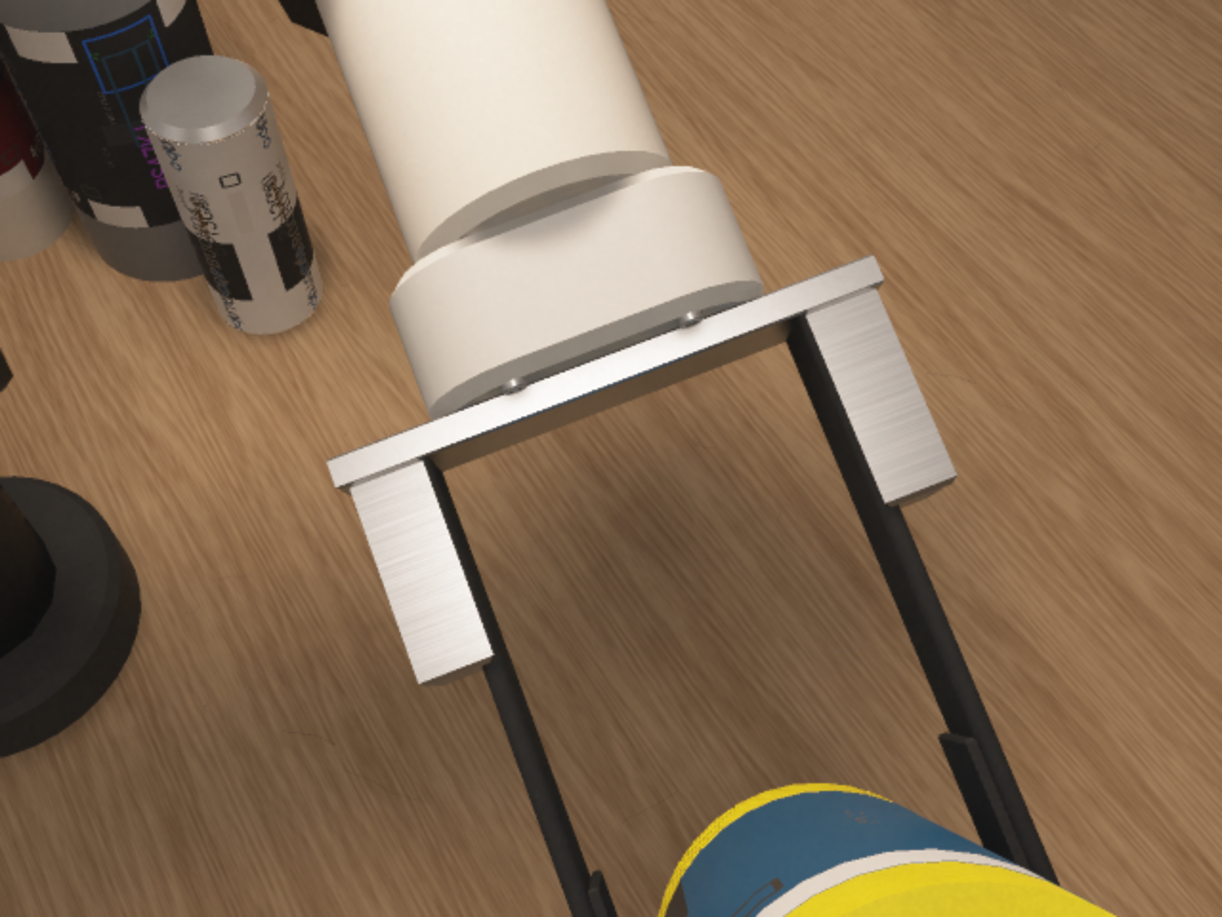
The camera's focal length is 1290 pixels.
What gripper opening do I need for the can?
51 millimeters.
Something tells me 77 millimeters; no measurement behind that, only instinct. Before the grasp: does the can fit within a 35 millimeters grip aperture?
No.
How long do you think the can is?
137 millimeters.
